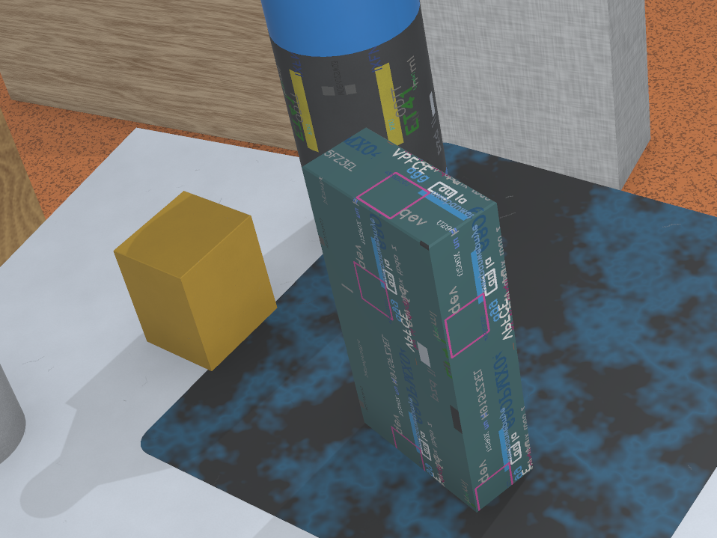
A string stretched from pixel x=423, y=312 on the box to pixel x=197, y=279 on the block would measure 19.4cm.
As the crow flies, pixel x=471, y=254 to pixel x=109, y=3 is 201.3cm.
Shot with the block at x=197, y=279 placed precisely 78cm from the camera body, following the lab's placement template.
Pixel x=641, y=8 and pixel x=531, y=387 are 153.9cm apart.
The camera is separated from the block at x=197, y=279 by 78cm.
